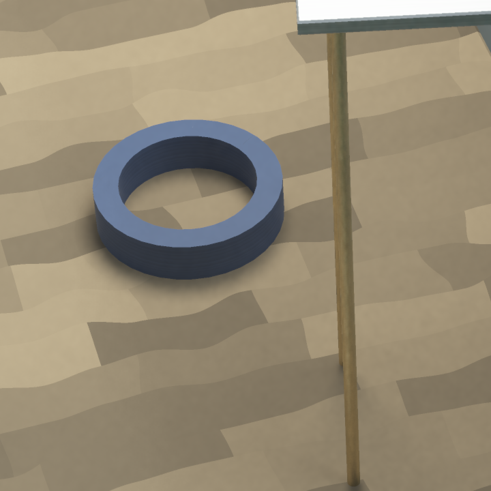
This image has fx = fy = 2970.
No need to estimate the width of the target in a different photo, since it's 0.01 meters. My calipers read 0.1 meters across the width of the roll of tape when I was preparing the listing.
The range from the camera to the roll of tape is 1.55 meters.
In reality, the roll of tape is 0.1 meters wide.
